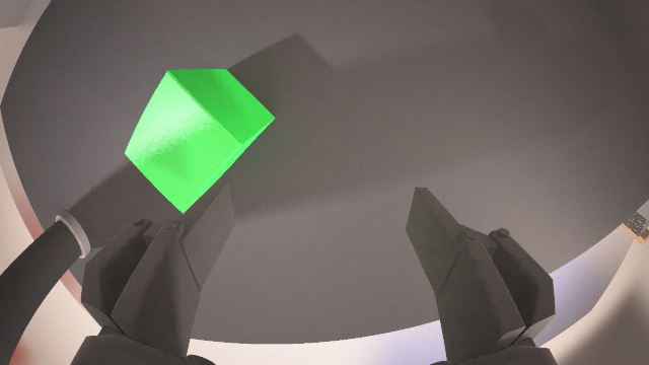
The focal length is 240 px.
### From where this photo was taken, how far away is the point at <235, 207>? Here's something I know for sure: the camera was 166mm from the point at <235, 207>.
I'll go with the given 166mm.

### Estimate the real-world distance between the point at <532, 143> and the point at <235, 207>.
Straight line: 236mm.

